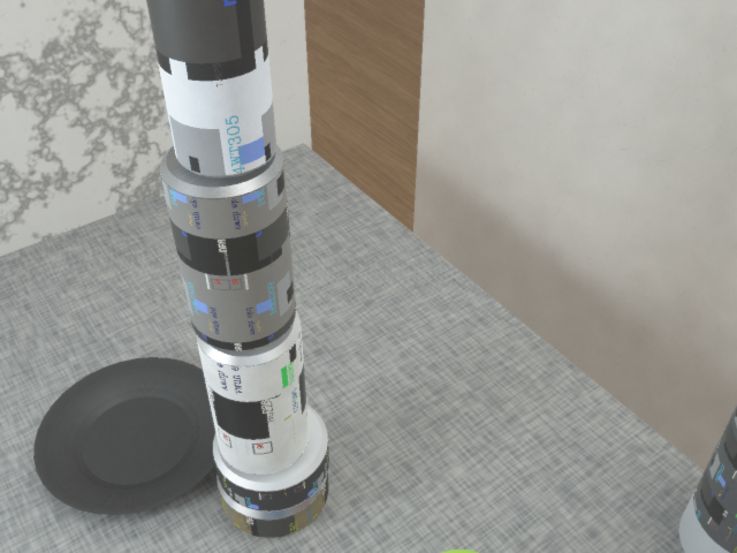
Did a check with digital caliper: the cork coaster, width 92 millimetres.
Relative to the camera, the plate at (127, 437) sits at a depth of 662 millimetres.
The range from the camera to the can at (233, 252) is 424 millimetres.
